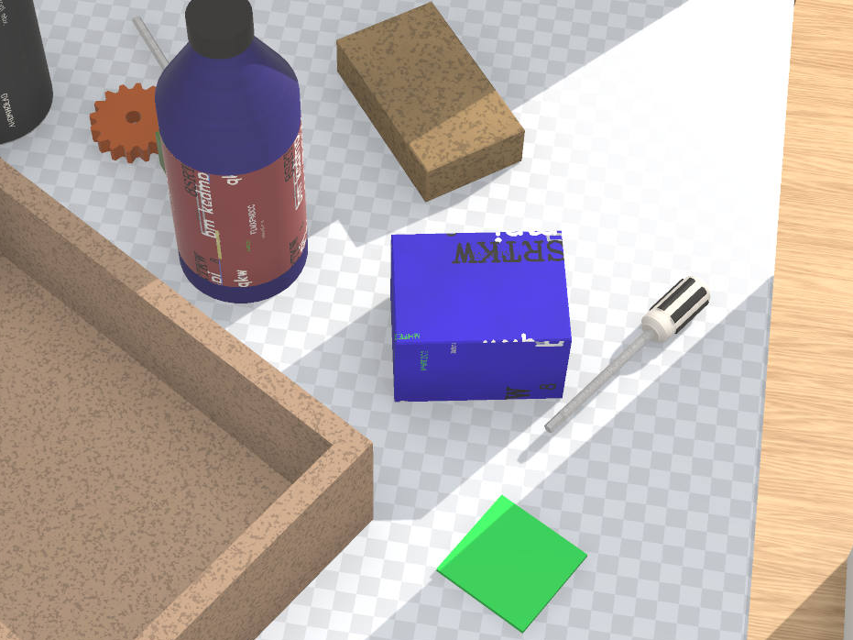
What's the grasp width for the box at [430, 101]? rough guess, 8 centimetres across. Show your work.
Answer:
Distance from the camera ≈ 101.6 cm
Opposite edges: (380, 133), (477, 67)
Size in the image = √((477 − 380)² + (133 − 67)²) = 117 px
Focal length ≈ 1890 px
Physical size = distance from the camera × size in the image / focal length = 101.6 × 117 / 1890 = 6.3 cm
